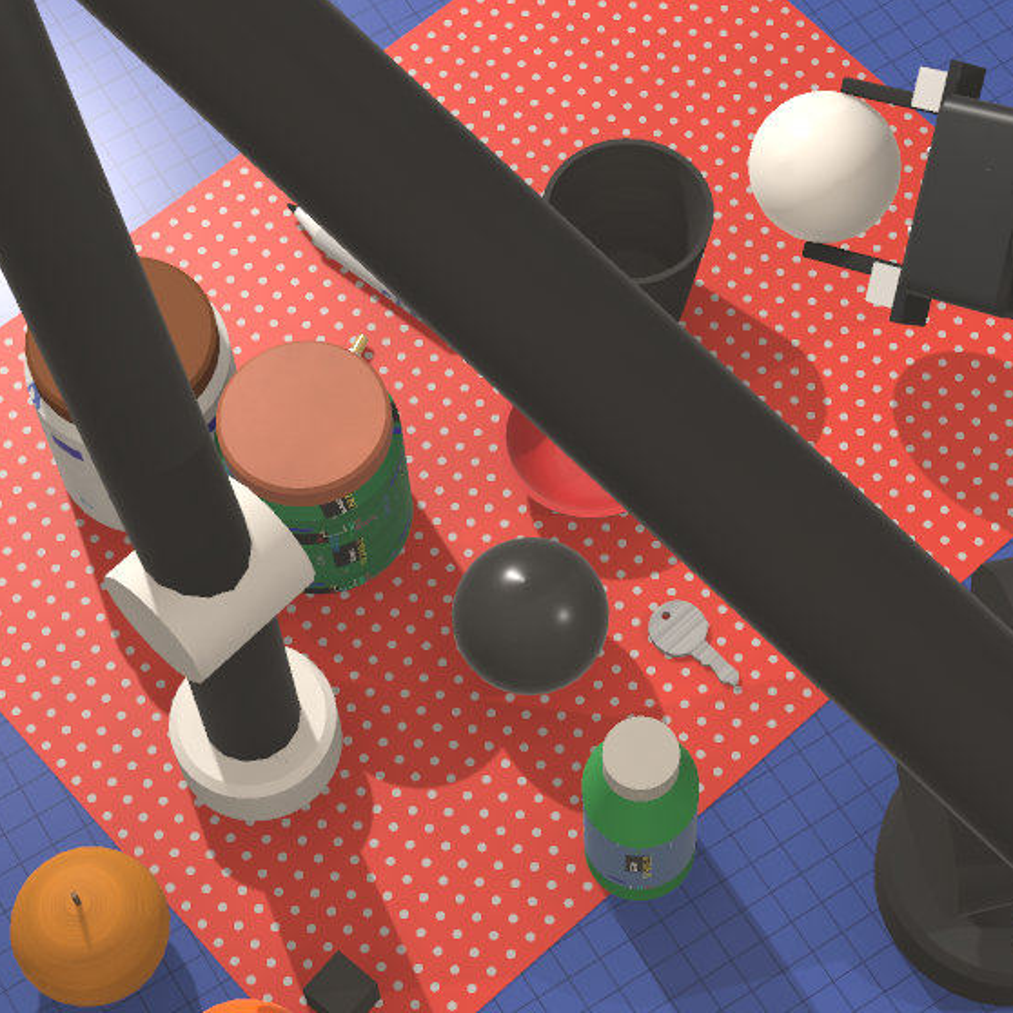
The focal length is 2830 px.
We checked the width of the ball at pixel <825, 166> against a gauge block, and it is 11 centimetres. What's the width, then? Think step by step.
Real size = 11.0 cm (given)
No estimate is needed, so the answer is 11.0 cm.
